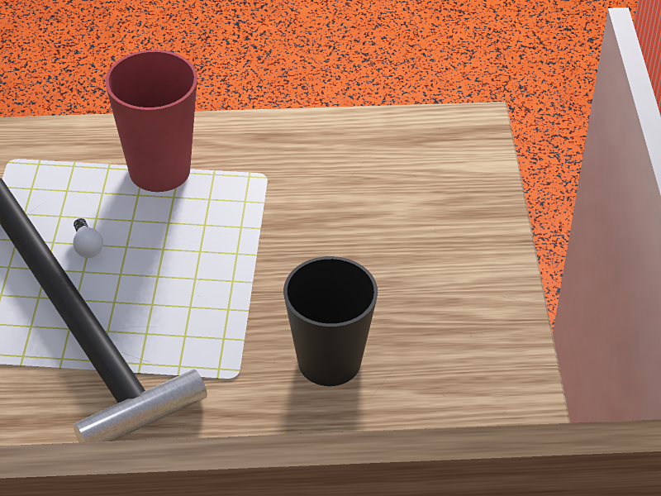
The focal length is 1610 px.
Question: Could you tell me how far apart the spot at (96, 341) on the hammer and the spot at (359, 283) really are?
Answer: 228 mm

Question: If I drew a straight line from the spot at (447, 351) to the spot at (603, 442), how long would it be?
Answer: Around 578 mm, point to point.

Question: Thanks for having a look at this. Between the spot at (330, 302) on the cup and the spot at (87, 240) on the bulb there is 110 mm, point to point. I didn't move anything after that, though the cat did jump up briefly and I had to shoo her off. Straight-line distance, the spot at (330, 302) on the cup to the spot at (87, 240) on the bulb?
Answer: I get 110 mm.

